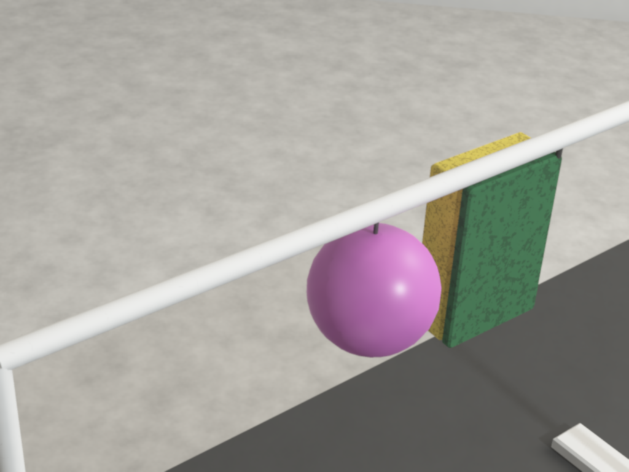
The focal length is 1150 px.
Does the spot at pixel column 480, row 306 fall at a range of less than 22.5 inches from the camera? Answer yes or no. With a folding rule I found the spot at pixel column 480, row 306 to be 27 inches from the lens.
No
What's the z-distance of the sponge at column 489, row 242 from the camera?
25.9 inches
